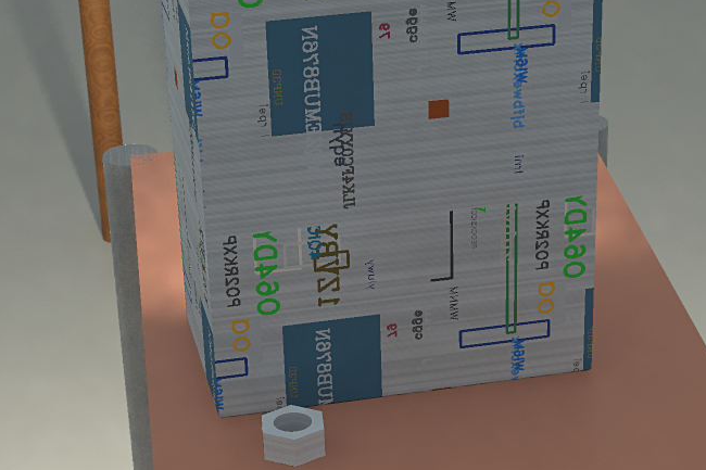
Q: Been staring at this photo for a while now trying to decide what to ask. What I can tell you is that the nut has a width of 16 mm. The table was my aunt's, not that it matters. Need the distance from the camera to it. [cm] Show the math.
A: Real size = 1.6 cm, as given
Endpoints: (263, 437), (323, 433)
Apparent size = sqrt((323 - 263)**2 + (437 - 433)**2) = 60 px
Focal length ~ 2120 px
Depth = focal length * real size / apparent size = 2120 * 1.6 / 60 = 56.5 cm
